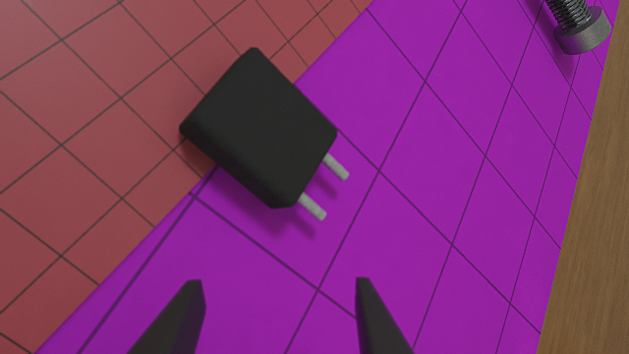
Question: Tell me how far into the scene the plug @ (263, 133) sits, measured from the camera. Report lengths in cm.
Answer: 12.8 cm or so.

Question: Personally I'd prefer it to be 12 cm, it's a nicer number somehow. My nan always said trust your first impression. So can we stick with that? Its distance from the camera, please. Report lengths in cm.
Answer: The depth is 12.8 cm.

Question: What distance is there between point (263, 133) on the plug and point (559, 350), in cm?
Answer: Straight line: 177.5 cm.

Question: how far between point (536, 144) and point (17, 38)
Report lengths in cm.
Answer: Somewhere around 27.3 cm.

